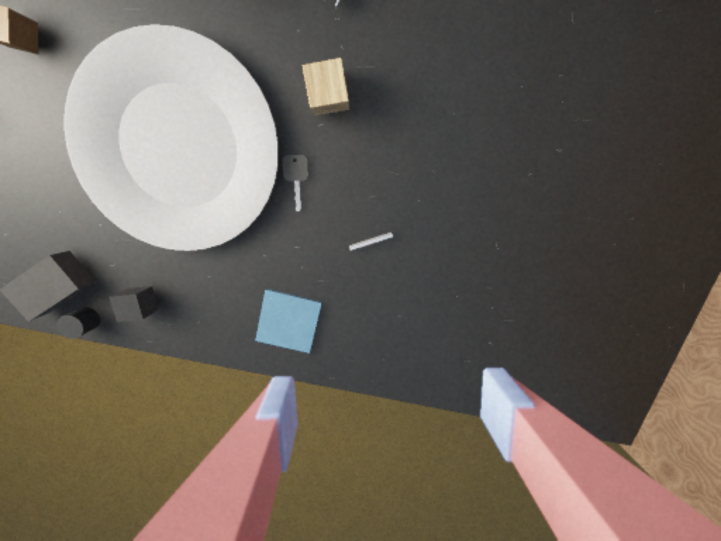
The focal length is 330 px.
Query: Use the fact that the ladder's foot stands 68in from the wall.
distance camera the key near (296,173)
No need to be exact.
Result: 14in
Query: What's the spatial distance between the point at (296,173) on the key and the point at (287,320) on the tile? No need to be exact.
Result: 7in
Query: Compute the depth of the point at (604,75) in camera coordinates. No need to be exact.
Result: 13in
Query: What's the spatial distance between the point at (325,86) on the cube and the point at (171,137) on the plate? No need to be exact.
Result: 7in
